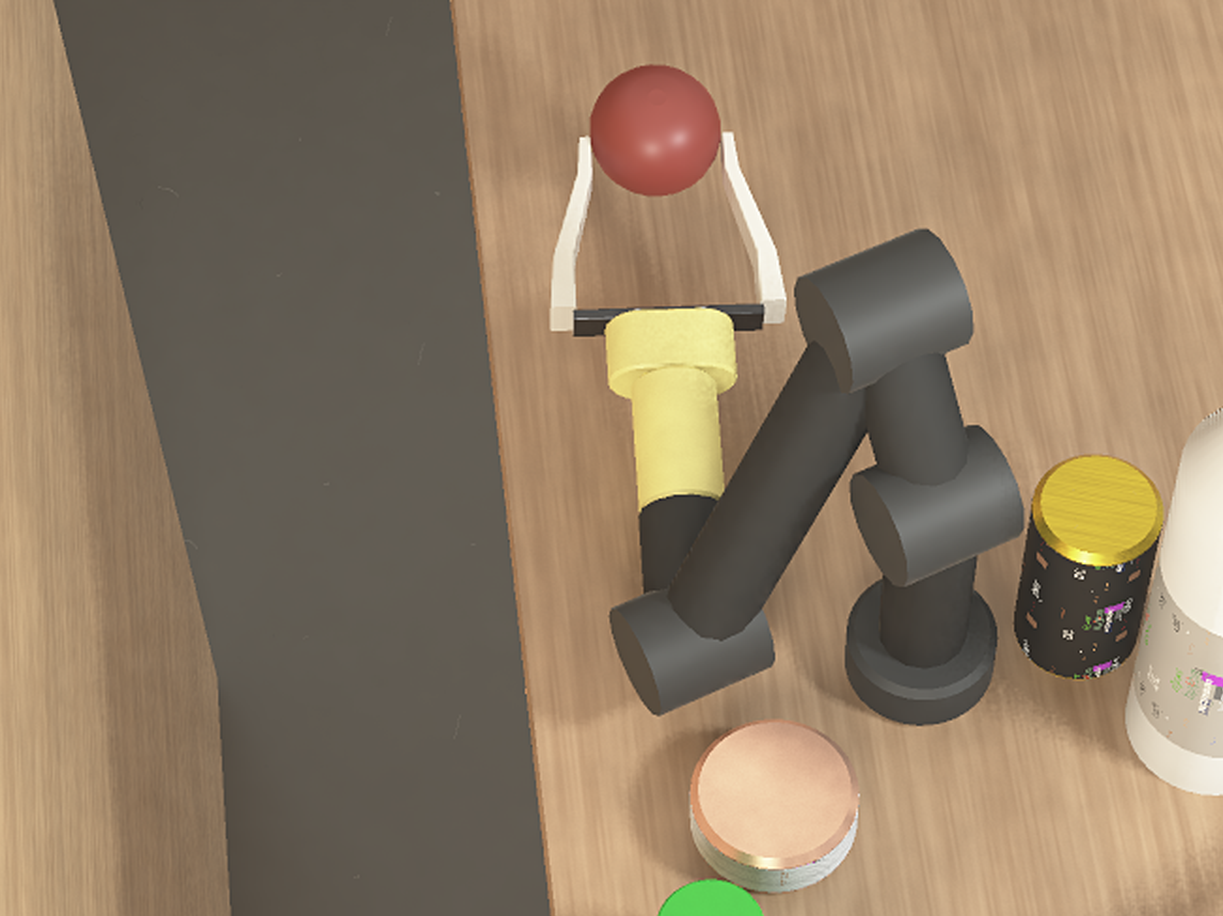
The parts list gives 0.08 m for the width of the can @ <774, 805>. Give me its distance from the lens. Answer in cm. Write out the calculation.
True span = 8.0 cm (as stated)
Edge pixels: (691, 805), (857, 805)
Span in pixels = 857 − 691 = 166 px
Focal length ≈ 3390 px
Distance = focal length × true span / span in pixels = 3390 × 8.0 / 166 = 163.4 cm
